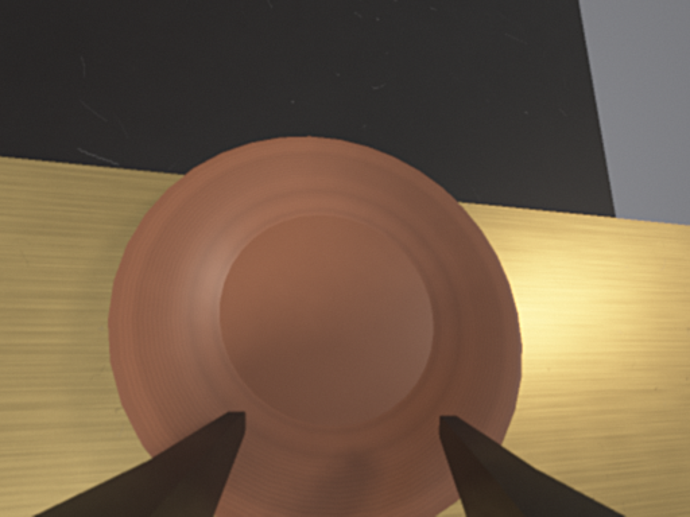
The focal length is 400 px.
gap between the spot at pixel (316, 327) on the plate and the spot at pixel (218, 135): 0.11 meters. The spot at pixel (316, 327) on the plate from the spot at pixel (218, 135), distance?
0.11 meters
